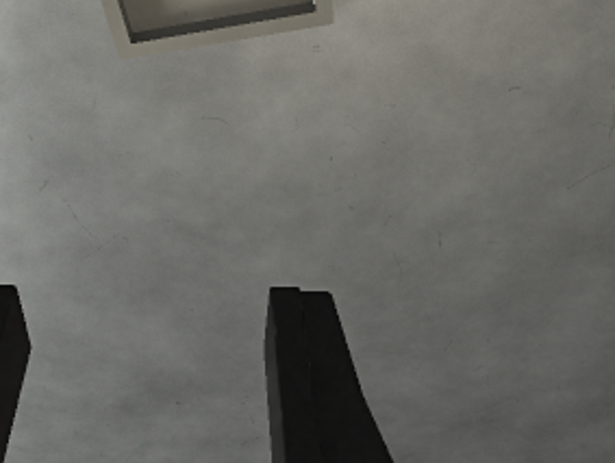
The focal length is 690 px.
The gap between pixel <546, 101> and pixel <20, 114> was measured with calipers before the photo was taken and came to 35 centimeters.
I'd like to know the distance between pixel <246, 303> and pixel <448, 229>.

17.9 centimeters

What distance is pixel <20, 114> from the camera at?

43.9 centimeters

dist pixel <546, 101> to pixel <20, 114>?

35 centimeters

